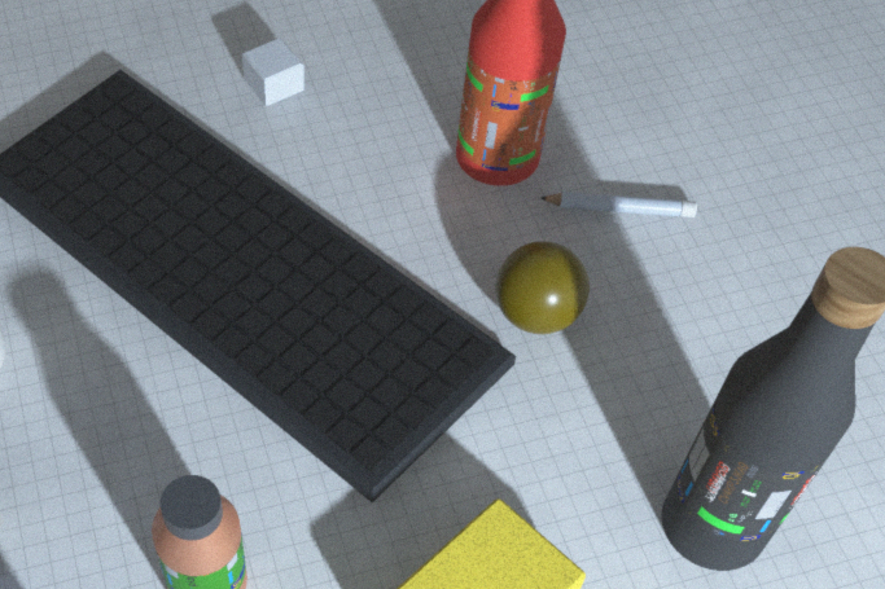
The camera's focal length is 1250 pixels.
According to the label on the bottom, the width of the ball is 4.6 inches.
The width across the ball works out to 4.6 inches.
